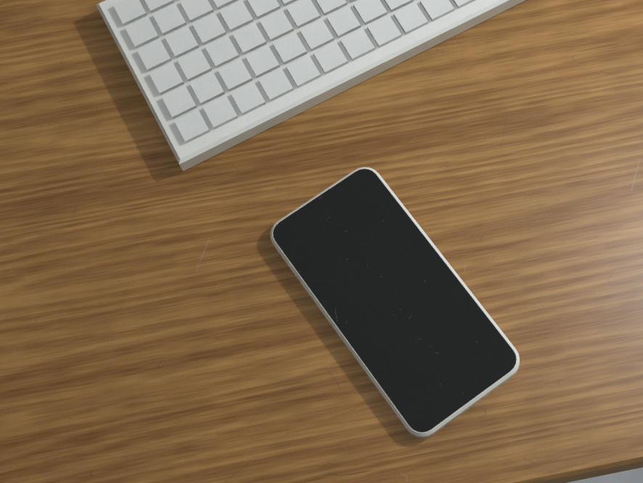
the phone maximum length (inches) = 6
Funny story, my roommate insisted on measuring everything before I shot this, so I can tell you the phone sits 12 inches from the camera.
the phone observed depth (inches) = 12
